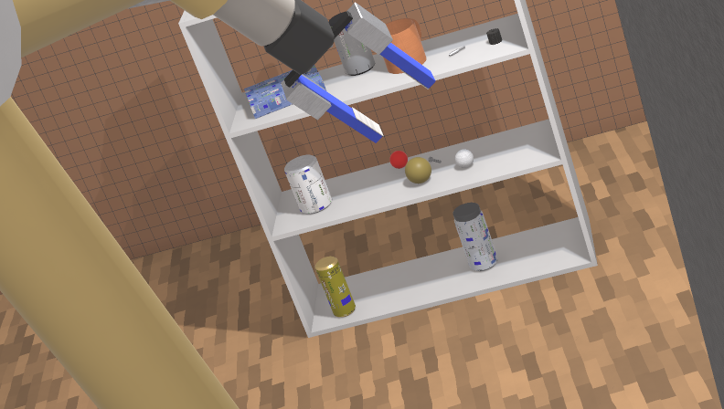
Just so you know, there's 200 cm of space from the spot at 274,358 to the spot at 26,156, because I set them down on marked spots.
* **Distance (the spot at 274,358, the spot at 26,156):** 200 cm
